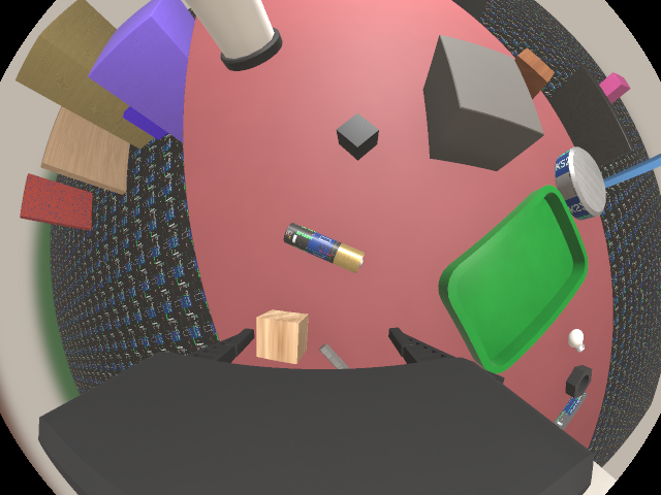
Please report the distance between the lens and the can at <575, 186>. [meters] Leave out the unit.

0.14

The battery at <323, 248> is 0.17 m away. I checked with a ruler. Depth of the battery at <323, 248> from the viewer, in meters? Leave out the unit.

0.17

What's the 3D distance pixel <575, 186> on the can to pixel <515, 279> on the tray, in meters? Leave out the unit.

0.12

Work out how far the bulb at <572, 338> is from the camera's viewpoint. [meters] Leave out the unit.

0.13

